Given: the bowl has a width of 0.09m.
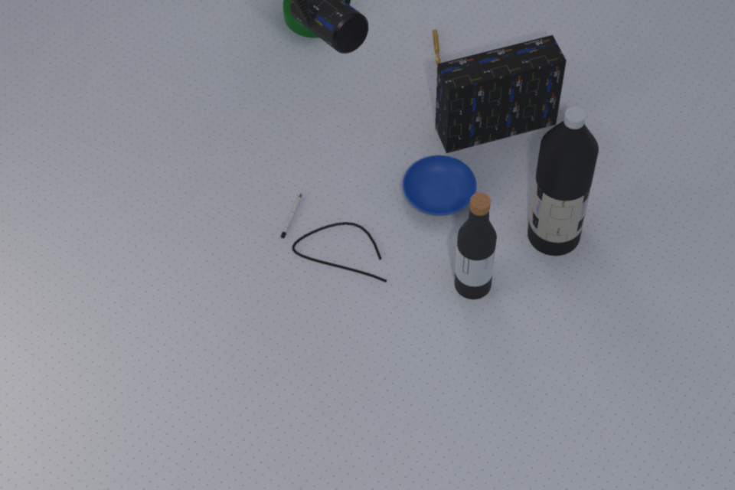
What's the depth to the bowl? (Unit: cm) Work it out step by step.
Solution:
Actual span ≈ 9.0 cm (given)
Edges: (403, 185), (475, 185)
Span in pixels = 475 − 403 = 72 px
Focal length ≈ 1280 px
Distance from the camera = focal length × actual span / span in pixels = 1280 × 9.0 / 72 = 160.0 cm
